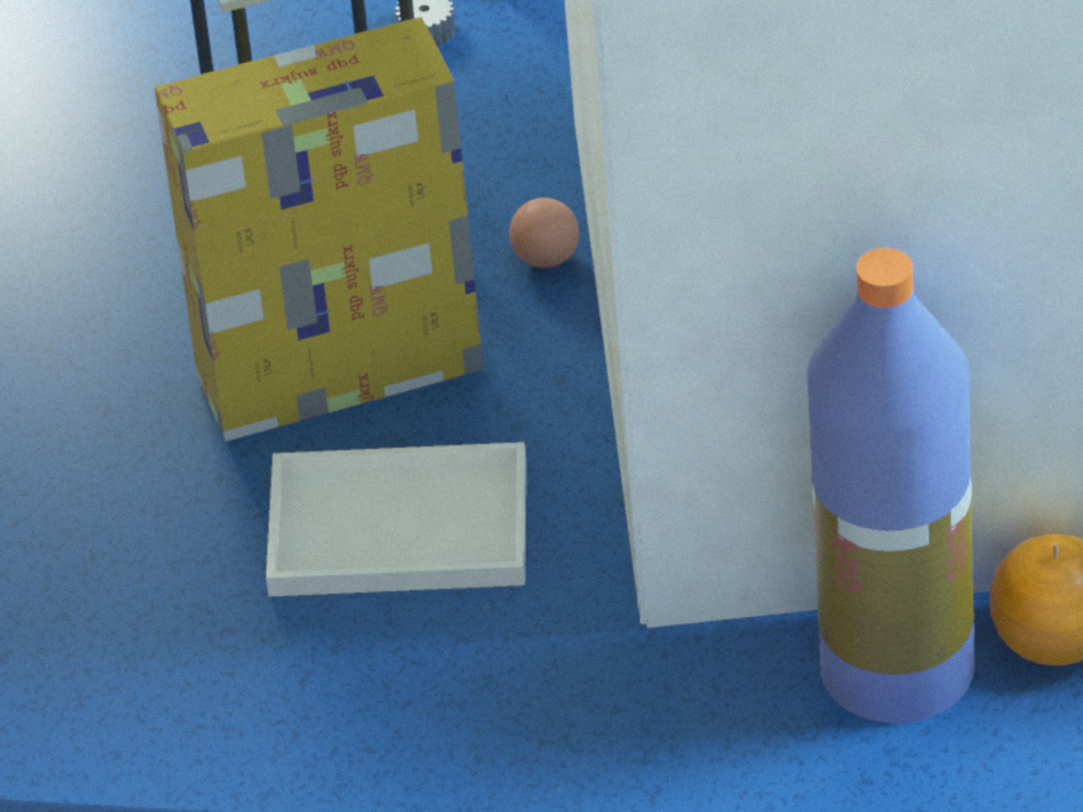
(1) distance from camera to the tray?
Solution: 3.34 meters
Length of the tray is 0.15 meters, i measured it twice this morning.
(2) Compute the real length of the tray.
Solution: 0.15 meters
